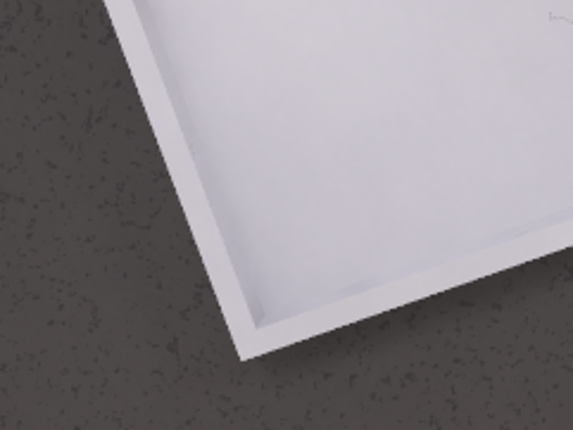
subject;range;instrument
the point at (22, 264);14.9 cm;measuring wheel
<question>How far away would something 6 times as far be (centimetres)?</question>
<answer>89.4</answer>
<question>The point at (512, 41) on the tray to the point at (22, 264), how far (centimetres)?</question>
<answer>7.4</answer>
